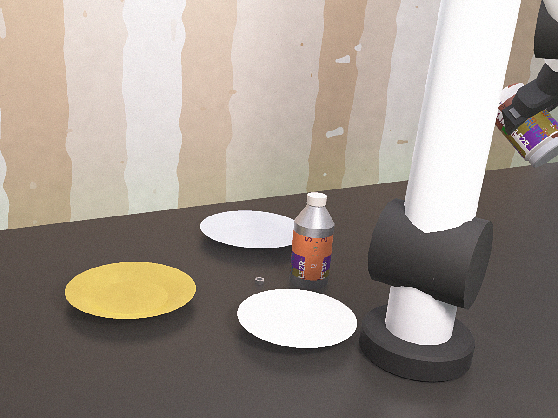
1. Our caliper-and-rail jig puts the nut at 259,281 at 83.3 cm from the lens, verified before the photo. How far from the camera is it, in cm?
83.3
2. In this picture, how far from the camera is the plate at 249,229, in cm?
103
